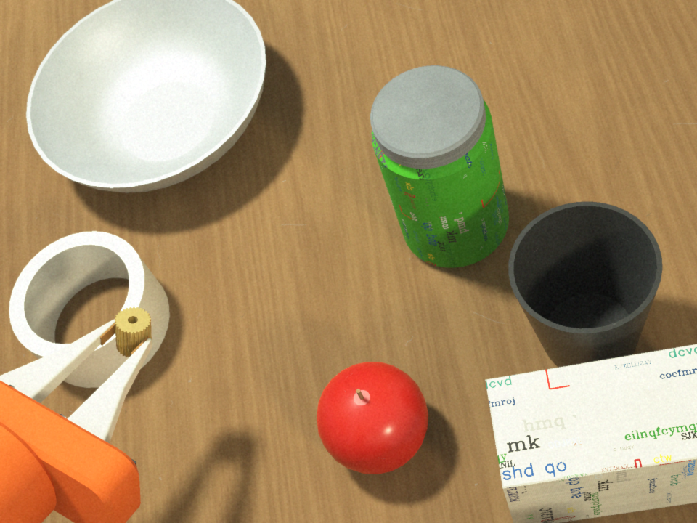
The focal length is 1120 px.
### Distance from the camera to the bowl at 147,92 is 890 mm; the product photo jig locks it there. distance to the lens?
Using the given value, 890 mm.

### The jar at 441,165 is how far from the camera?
That's 652 mm.

